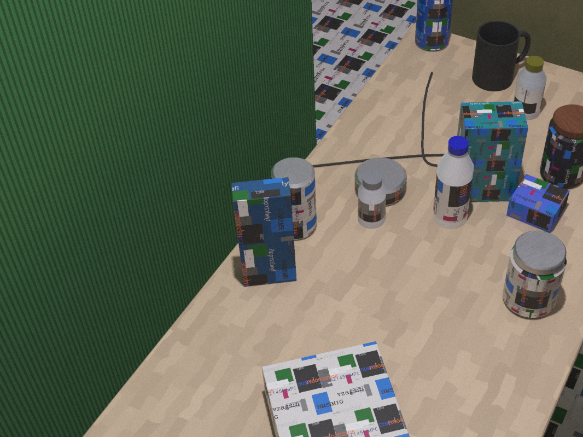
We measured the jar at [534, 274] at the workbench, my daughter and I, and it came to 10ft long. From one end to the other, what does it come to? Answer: About 0.4ft, going by the photo. Is 10ft a typo?
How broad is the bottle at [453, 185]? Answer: 0.2ft
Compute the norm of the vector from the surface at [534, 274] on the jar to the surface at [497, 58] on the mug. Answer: 1.7ft
